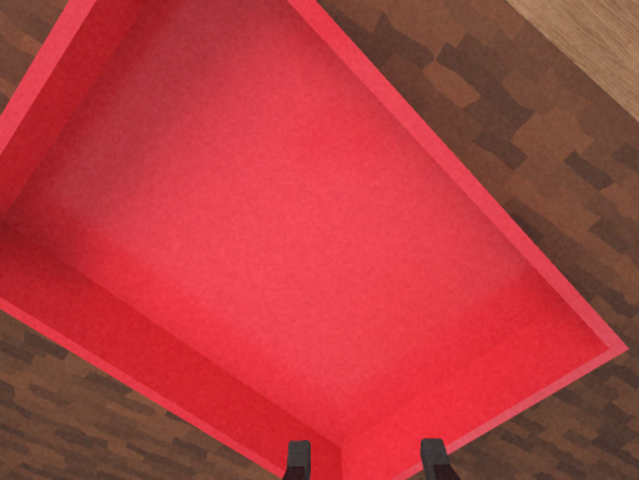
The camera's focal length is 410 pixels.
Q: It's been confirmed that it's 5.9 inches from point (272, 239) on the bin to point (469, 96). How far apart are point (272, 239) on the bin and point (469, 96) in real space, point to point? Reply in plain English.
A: Based on your figure, 5.9 inches.
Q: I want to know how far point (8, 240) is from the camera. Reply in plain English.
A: 10.6 inches.
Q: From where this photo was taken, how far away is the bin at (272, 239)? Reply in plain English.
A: 11 inches from the camera.
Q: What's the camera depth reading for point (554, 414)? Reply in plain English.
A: Depth: 14 inches.
